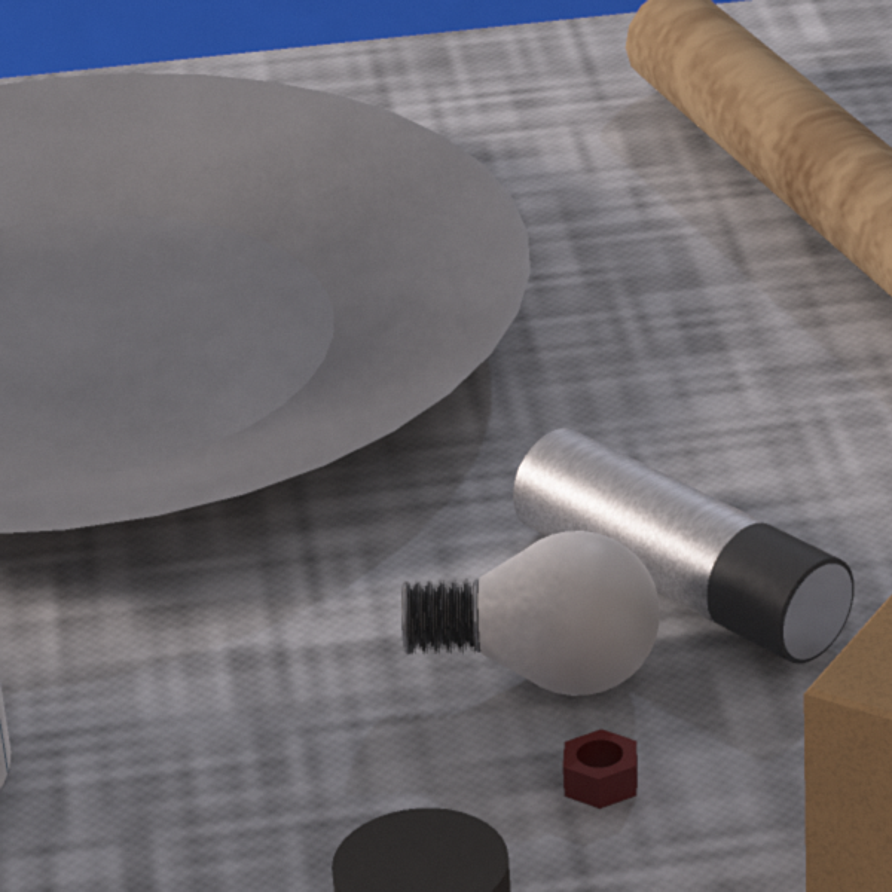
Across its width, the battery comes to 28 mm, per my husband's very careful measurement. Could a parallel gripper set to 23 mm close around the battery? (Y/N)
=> N
